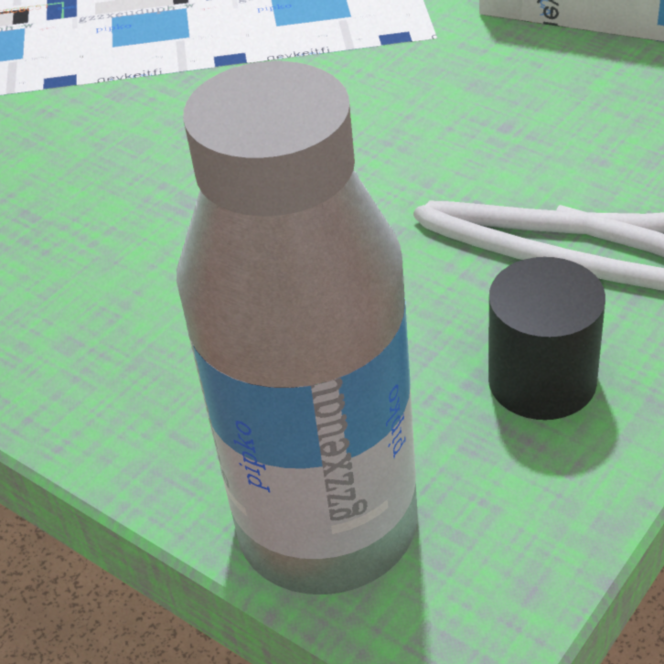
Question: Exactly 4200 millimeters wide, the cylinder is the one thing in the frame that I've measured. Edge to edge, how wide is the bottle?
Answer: 44 millimeters.

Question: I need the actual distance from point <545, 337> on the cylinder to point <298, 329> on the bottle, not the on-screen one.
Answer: 93 millimeters.

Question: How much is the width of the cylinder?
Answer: That 4200 millimeters doesn't fit this picture. I'd estimate 29 millimeters.

